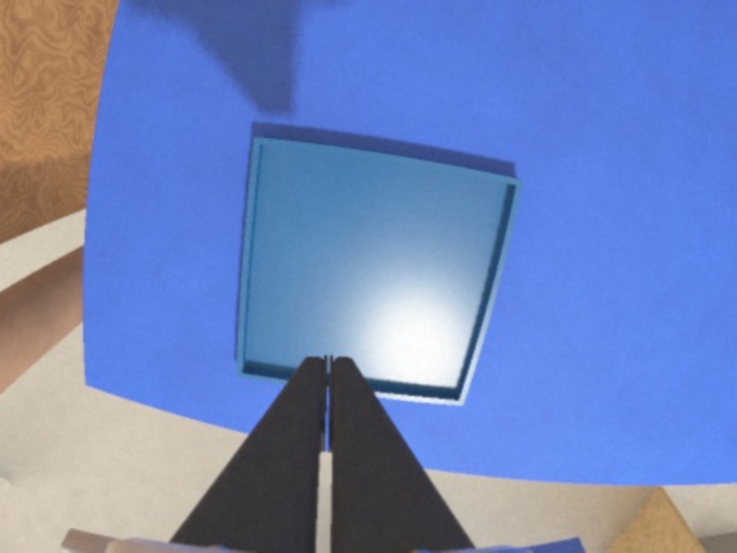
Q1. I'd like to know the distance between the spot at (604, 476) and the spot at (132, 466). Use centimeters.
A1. 159.4

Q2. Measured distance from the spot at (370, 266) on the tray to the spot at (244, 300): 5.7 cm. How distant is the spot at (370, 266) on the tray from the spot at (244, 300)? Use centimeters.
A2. 5.7

